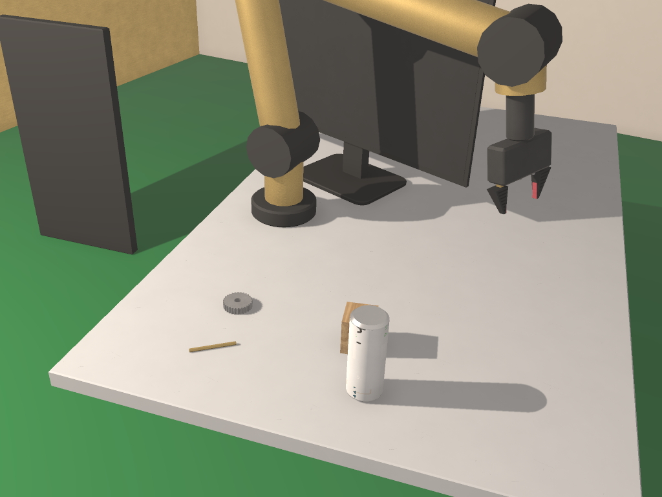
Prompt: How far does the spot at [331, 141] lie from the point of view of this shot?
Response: Its depth is about 70.6in.

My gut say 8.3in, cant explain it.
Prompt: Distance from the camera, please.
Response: I'd estimate 70.6in.

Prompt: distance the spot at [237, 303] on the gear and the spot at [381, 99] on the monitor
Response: Estimated: 21.8in.

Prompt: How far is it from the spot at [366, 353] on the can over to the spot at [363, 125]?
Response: 27.5in or so.

